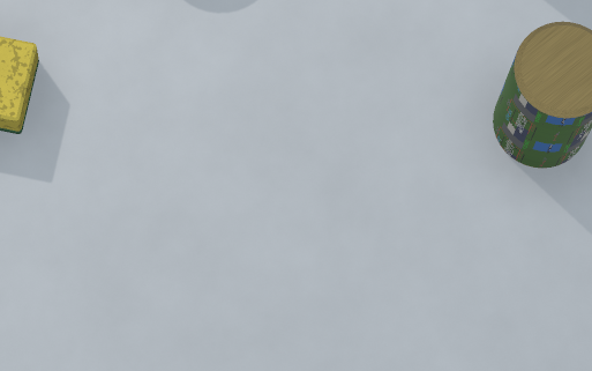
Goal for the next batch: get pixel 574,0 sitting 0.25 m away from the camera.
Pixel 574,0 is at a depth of 1.75 m.
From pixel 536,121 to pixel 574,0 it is 0.16 m.
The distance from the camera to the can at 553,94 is 1.6 m.
